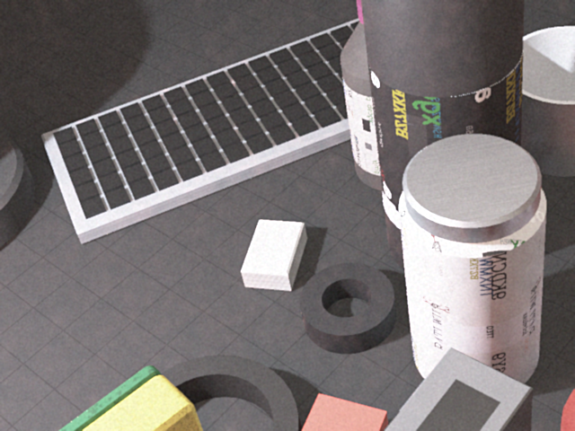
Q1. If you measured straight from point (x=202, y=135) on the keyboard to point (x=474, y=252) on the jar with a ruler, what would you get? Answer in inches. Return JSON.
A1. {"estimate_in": 13}

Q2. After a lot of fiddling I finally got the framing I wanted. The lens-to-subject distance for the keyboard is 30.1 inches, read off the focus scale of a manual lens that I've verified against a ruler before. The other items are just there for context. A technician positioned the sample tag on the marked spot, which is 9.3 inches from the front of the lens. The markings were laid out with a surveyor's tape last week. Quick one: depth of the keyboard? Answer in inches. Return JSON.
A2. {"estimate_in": 30.1}

